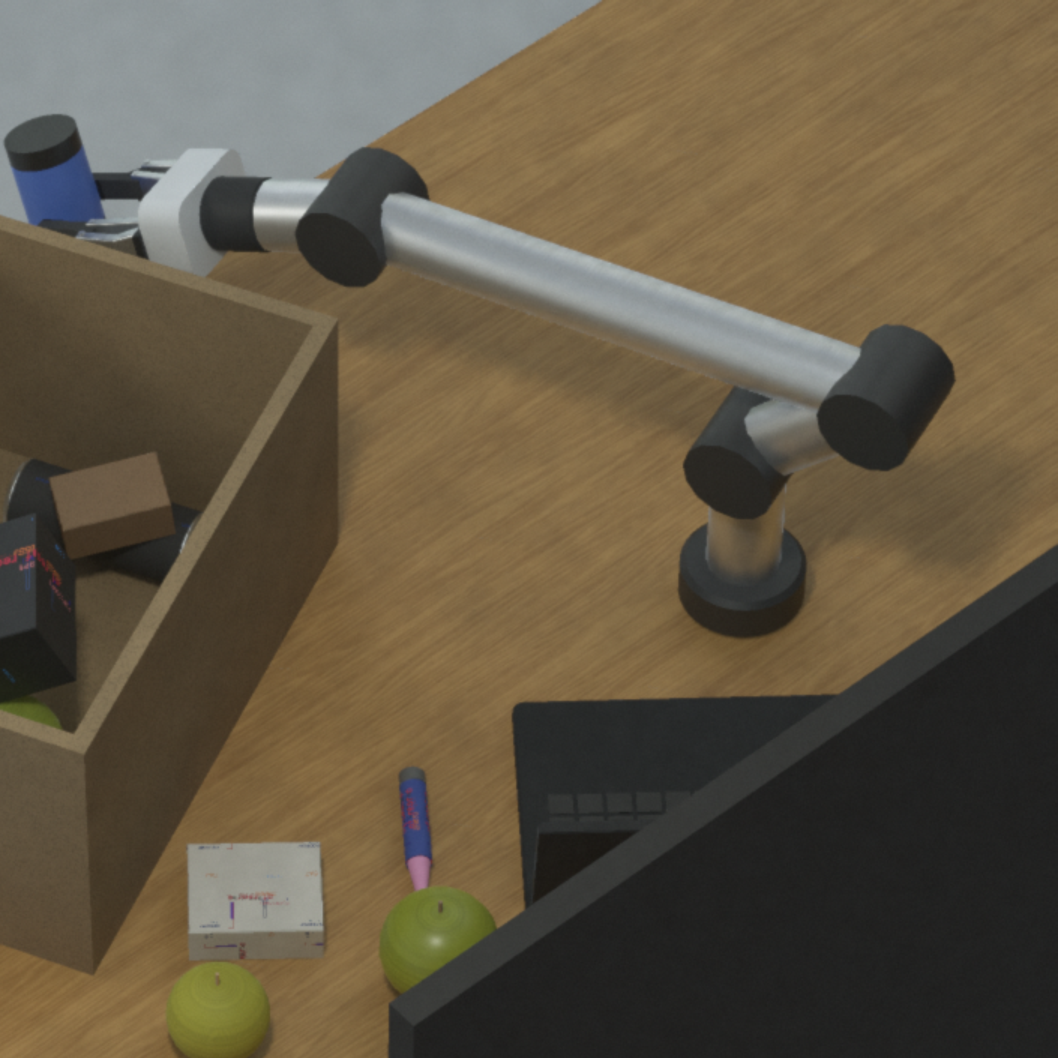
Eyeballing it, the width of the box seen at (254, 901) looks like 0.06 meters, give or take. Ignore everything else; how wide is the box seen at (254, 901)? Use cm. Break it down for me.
Depth ≈ 431.5 cm
Opposite edges: (187, 902), (321, 899)
Span in the image = √((321 − 187)² + (902 − 899)²) = 134 px
Focal length ≈ 6770 px
Physical span = depth × span in the image / focal length = 431.5 × 134 / 6770 = 8.5 cm
